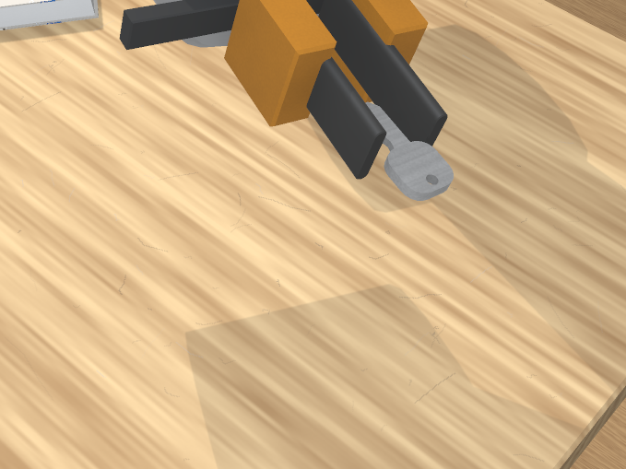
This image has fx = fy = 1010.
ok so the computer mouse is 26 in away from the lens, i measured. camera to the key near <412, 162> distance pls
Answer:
12 in
